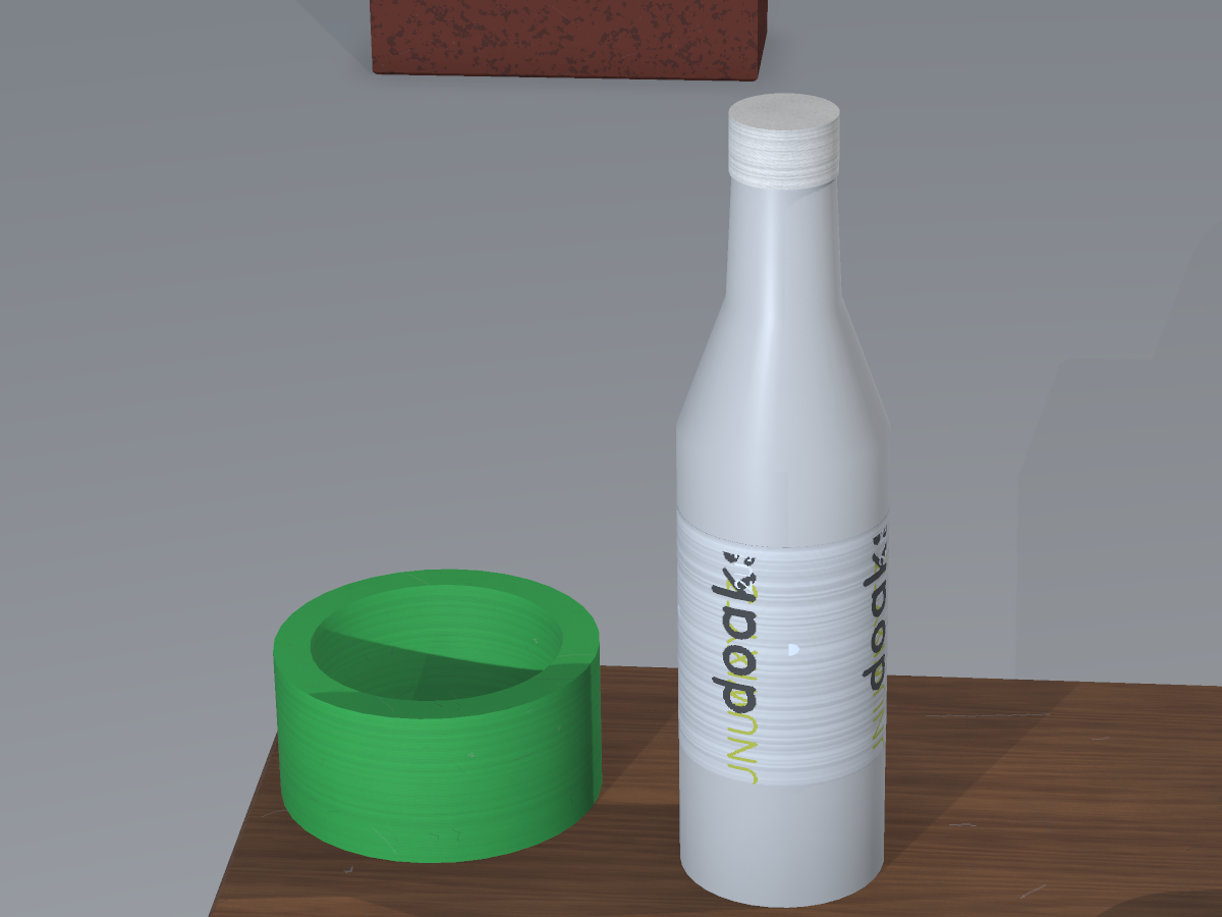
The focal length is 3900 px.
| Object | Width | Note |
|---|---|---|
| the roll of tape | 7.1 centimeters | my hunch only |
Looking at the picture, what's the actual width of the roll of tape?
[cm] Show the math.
Depth ≈ 116.2 cm
Opposite edges: (277, 719), (600, 712)
Span in the image = √((600 - 277)² + (719 - 712)²) = 323 px
Actual span = depth × span in the image / focal length = 116.2 × 323 / 3900 = 9.6 cm
